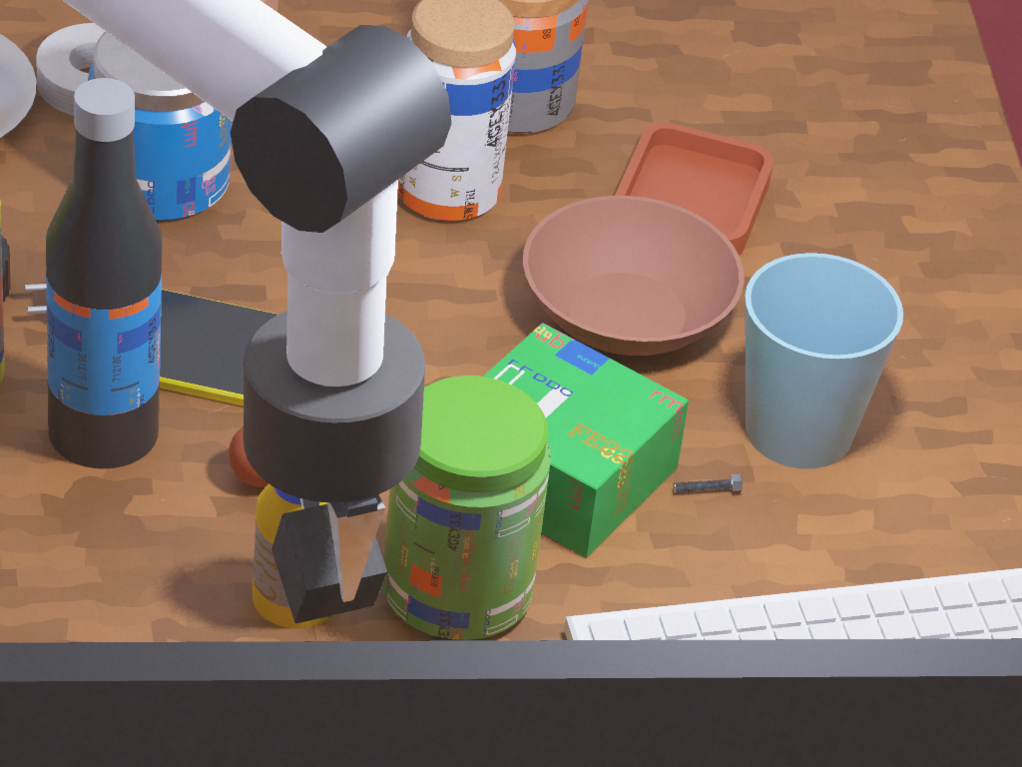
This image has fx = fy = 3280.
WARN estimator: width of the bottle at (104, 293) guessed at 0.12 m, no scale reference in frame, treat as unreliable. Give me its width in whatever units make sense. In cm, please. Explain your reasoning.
Distance ≈ 170.0 cm
Opposite edges: (46, 273), (161, 273)
Size in pixels = 161 − 46 = 115 px
Actual size = distance × size in pixels / focal length = 170.0 × 115 / 3280 = 6.0 cm
